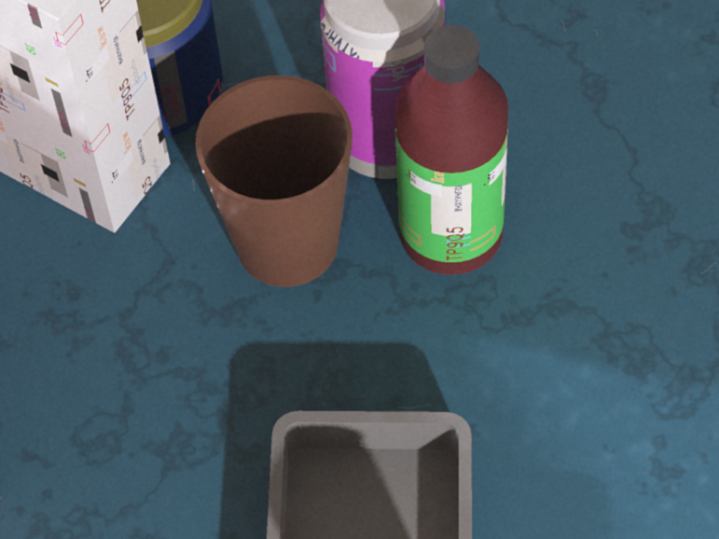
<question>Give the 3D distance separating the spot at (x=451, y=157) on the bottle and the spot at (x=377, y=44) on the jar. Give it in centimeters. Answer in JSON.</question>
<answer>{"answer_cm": 8.3}</answer>
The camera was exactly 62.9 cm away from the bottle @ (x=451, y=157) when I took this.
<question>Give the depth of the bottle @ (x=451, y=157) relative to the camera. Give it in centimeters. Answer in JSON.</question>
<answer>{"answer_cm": 62.9}</answer>
